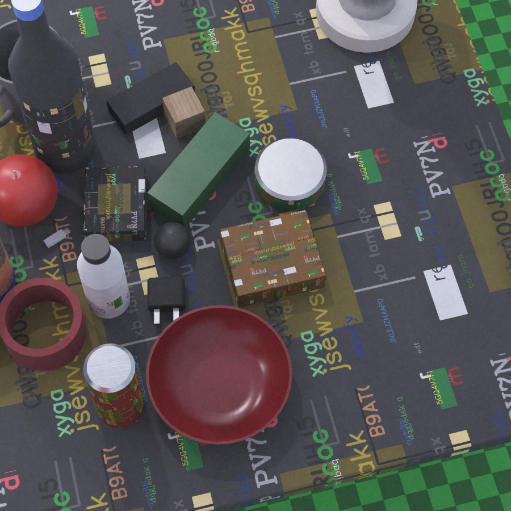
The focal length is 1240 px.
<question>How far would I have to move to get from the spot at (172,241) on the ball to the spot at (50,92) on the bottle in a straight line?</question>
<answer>They're about 0.22 metres apart.</answer>
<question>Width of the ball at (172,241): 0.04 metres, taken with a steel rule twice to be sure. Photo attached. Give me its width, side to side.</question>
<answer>According to the information above, 0.04 metres.</answer>
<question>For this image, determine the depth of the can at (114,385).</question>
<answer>The camera is 1.2 metres from the can at (114,385).</answer>
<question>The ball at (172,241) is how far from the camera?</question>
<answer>That's 1.36 metres.</answer>
